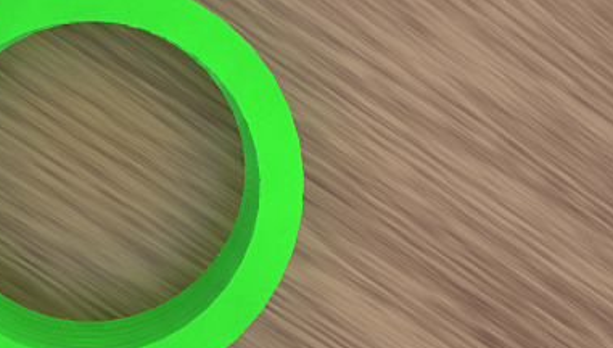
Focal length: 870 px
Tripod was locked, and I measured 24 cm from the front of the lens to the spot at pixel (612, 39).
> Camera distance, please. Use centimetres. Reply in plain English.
You said it's 24 cm.
